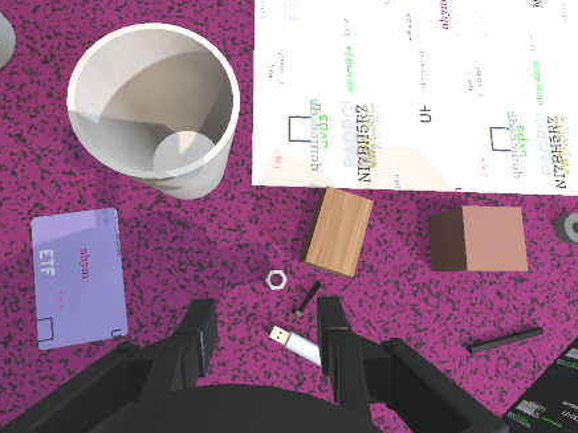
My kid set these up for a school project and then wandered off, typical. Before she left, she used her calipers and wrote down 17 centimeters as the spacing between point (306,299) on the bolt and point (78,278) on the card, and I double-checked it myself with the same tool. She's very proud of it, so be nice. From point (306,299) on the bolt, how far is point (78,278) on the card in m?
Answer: 0.17
